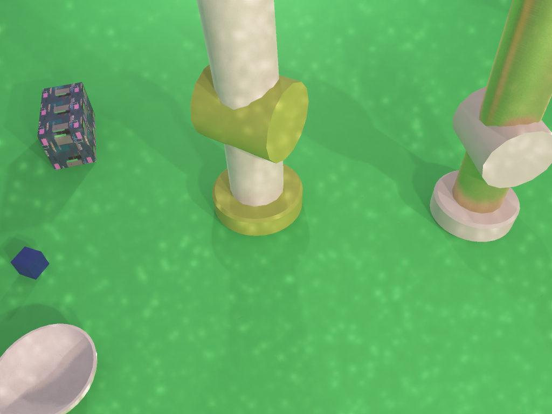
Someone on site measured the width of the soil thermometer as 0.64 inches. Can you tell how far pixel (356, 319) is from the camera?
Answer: approx. 22 inches
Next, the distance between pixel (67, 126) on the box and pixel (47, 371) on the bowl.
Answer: approx. 15 inches
